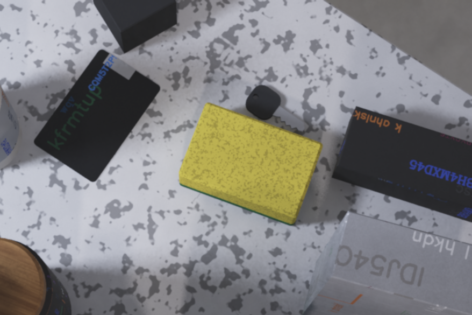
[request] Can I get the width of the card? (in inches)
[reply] about 2.1 in
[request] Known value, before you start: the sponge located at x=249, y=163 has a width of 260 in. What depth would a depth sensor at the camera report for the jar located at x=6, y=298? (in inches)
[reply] about 26.2 in
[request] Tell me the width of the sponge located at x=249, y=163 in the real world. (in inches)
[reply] About 3.4 in, going by the photo. Is 260 in a typo?
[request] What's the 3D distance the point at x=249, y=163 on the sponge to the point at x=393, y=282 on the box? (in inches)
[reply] about 7.6 in
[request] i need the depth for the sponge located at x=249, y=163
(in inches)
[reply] about 31 in
